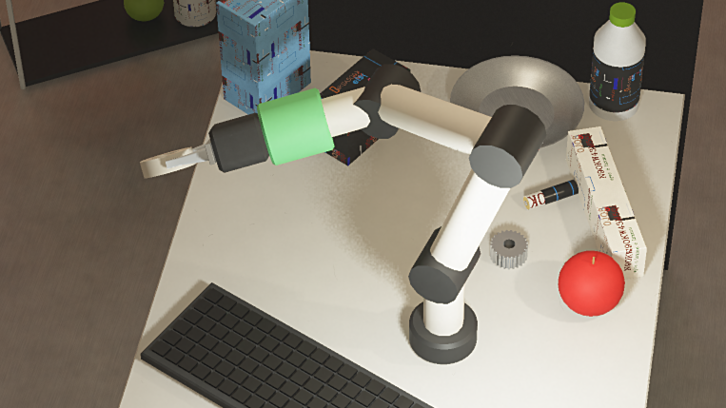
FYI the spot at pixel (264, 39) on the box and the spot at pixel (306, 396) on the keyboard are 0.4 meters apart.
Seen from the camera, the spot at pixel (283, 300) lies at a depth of 2.2 meters.
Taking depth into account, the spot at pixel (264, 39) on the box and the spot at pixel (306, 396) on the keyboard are 0.4 meters apart.
